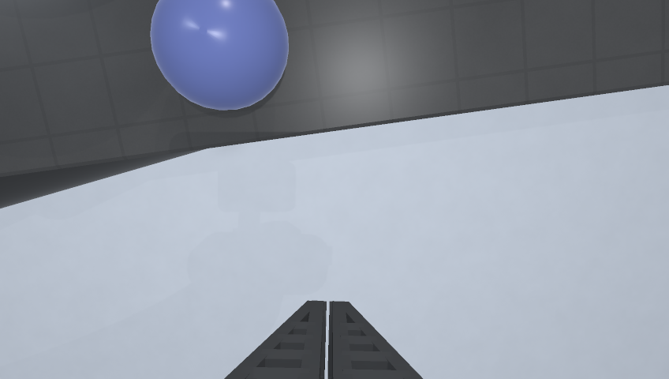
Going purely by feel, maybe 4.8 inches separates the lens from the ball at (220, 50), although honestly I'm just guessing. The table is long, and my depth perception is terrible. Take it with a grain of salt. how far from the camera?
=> approx. 6.1 inches
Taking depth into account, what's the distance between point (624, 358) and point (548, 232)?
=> approx. 17.2 inches
